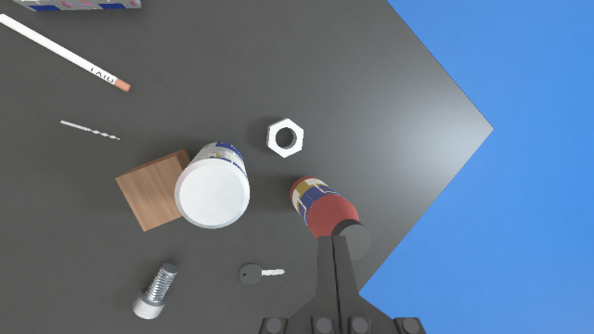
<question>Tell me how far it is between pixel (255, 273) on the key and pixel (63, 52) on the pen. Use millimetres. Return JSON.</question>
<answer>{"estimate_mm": 312}</answer>
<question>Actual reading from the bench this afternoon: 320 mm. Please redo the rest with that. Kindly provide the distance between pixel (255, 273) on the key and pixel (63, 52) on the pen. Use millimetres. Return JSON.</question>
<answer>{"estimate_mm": 320}</answer>
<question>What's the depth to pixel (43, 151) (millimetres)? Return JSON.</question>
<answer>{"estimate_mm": 304}</answer>
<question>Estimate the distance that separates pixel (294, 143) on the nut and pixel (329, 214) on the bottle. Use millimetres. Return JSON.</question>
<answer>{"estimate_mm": 116}</answer>
